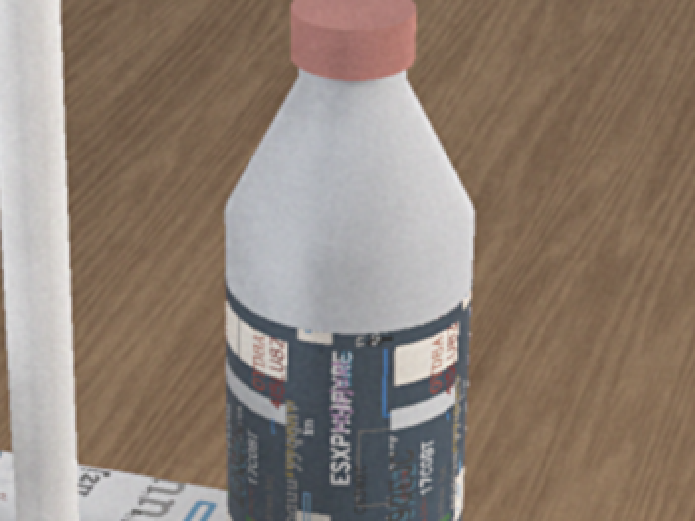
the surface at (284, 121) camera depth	65 centimetres
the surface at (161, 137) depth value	248.8 centimetres
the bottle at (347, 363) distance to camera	65.2 centimetres
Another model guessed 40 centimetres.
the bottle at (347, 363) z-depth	65.2 centimetres
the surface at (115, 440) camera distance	199.4 centimetres
